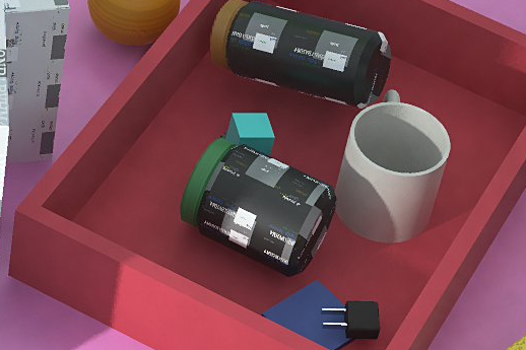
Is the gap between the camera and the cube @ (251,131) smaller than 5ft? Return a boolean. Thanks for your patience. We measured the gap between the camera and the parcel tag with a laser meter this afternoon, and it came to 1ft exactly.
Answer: false
